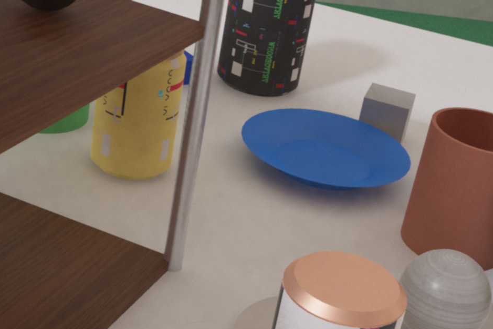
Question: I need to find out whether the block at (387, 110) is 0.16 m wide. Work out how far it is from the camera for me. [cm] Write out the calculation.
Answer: Actual size: about 4.2 cm
Opposite edges: (362, 106), (409, 119)
Apparent size = sqrt((409 - 362)^2 + (119 - 106)^2) = 49 px
Focal length: about 1000 px
Depth = focal length * actual size / apparent size = 1000 * 4.2 / 49 = 85.7 cm
